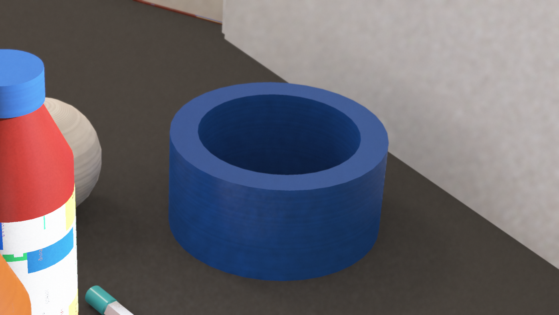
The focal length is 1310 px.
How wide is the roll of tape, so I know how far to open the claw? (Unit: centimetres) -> 9.9 cm
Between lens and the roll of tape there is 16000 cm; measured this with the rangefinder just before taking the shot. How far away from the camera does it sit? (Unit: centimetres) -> I think there's been a mix-up: it looks like 56.9 cm, not 16000 cm.
